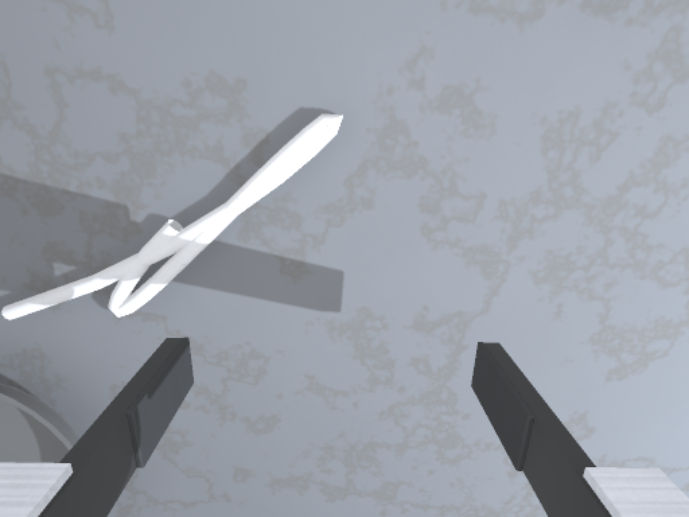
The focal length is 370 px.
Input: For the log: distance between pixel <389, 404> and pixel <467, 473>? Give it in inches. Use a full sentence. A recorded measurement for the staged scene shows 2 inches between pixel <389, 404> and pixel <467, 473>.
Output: The vector from pixel <389, 404> to pixel <467, 473> has a length of 2 inches.
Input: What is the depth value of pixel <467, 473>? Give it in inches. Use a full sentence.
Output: The camera sees pixel <467, 473> at a depth of 6.4 inches.
